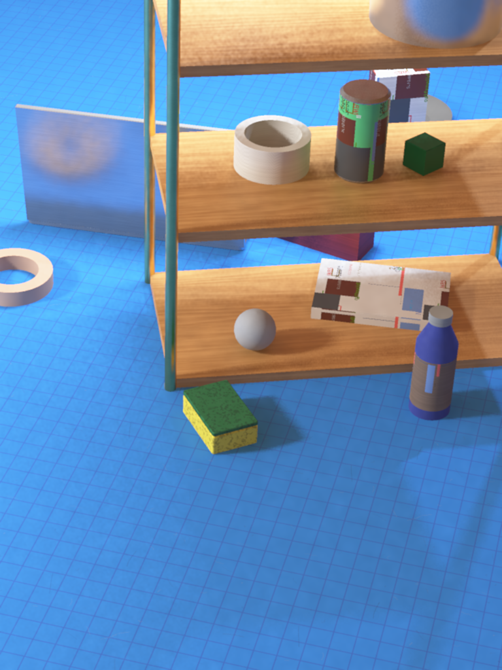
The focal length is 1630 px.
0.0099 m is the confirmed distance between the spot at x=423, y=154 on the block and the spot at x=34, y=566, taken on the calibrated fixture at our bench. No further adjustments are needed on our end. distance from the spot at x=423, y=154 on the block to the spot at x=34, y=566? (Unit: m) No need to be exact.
I think there's been a mix-up: it looks like 0.7 m, not 0.0099 m.
